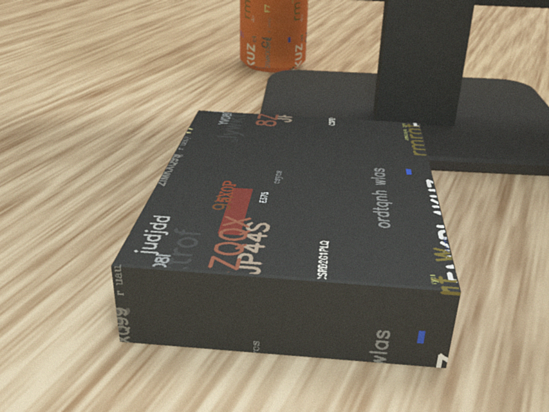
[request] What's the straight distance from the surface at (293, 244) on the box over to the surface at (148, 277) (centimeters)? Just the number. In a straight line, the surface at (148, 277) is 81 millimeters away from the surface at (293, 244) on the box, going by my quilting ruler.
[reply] 8.1
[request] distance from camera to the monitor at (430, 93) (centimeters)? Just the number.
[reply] 61.9
